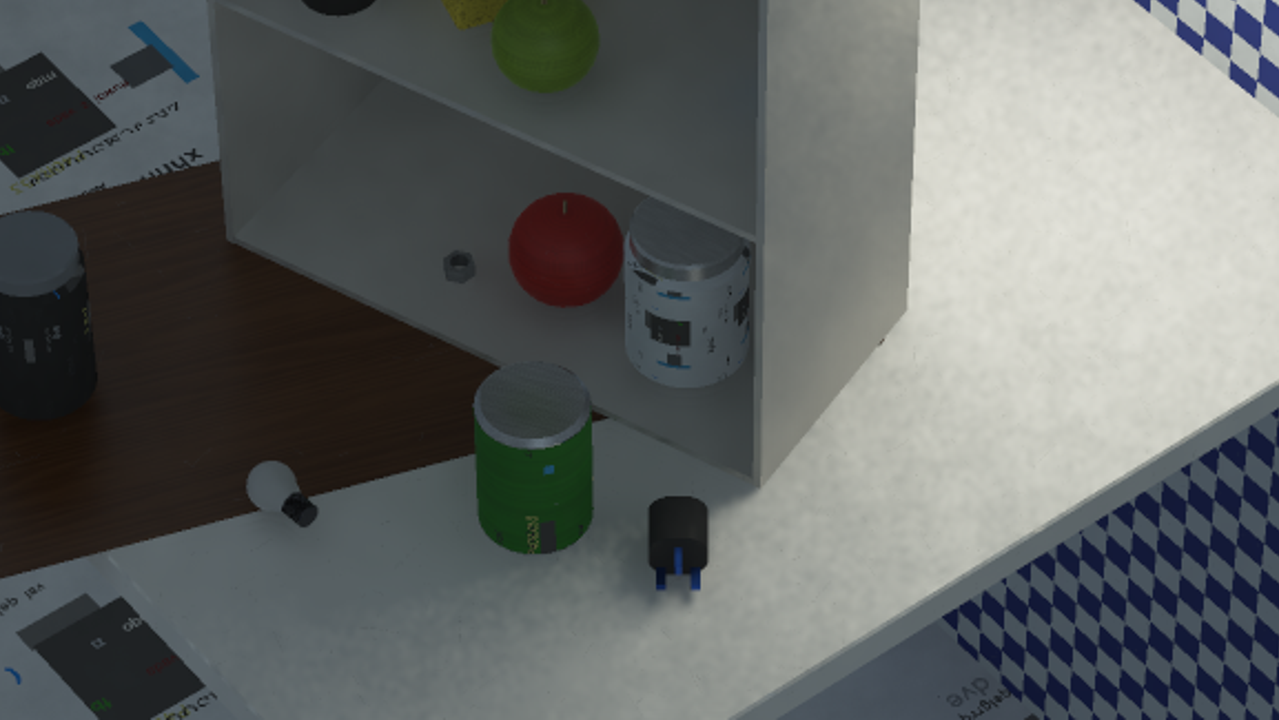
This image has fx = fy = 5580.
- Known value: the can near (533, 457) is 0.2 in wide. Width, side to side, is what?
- Roughly 0.2 feet. The 0.2 in figure must have the wrong number or unit.
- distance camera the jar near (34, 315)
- 11.7 feet
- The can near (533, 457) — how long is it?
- 0.4 feet
